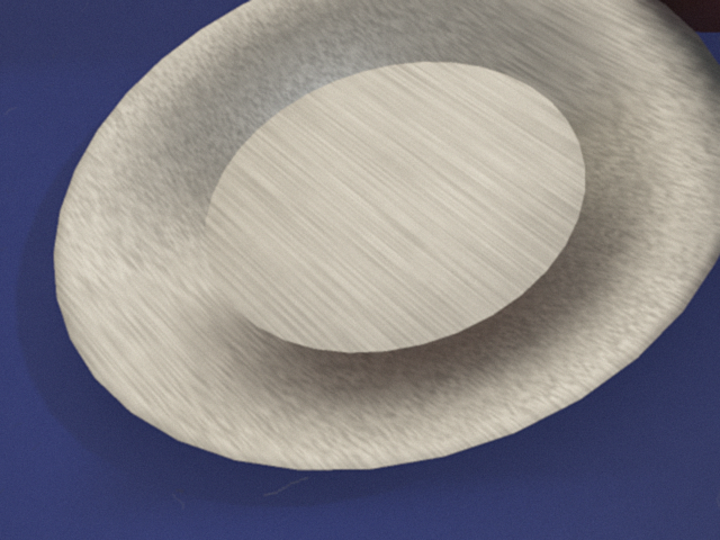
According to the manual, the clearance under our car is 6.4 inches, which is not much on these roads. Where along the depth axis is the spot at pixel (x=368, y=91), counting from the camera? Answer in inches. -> about 16.9 inches
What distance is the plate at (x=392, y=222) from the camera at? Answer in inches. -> about 15.2 inches
